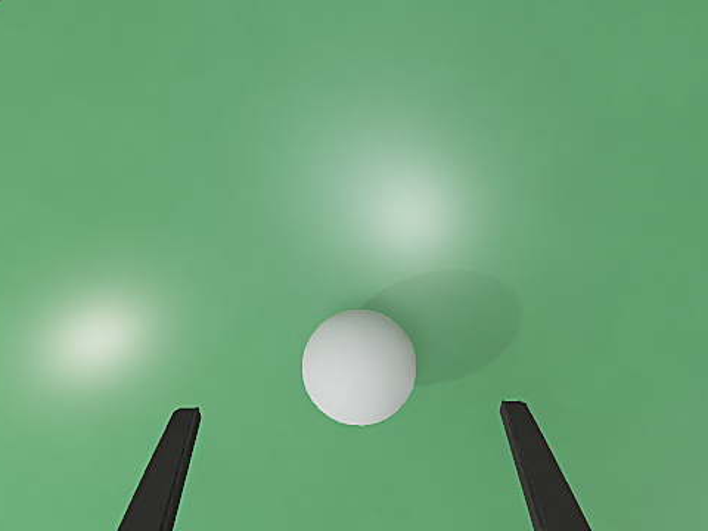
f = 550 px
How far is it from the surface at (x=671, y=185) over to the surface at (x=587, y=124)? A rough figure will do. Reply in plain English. ~6 cm
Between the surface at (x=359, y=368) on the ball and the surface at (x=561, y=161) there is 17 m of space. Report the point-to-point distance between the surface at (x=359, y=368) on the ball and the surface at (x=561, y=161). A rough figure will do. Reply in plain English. 17 m can't be right. It looks like about 17 cm.
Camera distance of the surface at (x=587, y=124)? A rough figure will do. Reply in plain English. I'd say 31 cm.
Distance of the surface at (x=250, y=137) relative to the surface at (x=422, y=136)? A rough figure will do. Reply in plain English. Looks like 11 cm.
